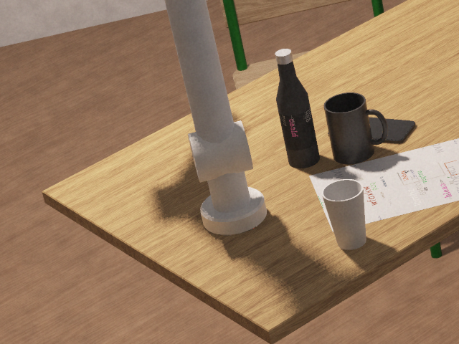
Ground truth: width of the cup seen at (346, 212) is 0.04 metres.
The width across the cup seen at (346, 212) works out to 0.04 metres.
